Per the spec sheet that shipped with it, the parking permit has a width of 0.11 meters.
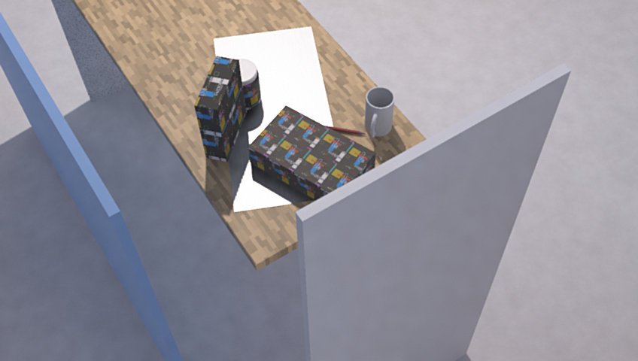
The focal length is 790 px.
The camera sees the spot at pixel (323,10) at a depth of 3.23 meters.
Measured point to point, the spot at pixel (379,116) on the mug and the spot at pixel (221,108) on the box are 0.38 meters apart.
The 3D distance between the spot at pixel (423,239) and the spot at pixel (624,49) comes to 1.97 meters.
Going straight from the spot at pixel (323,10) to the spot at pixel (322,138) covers 1.52 meters.
